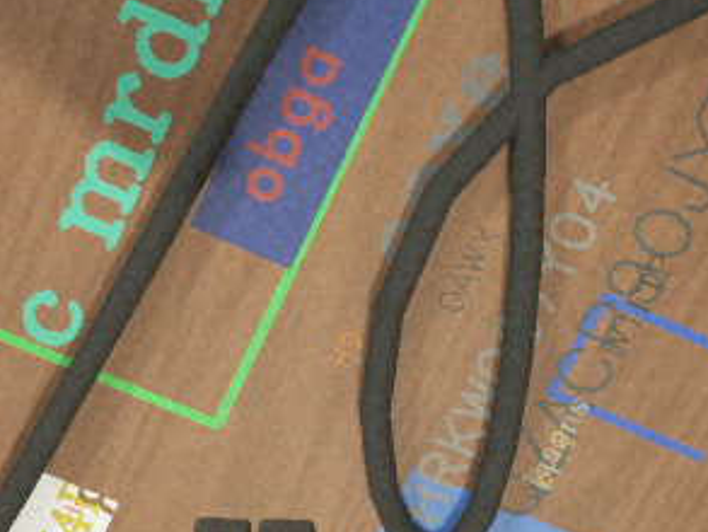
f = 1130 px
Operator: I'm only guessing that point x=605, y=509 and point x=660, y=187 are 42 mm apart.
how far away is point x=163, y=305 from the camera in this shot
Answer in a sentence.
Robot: The camera is 211 mm from point x=163, y=305.
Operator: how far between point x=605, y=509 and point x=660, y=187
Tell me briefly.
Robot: approx 65 mm
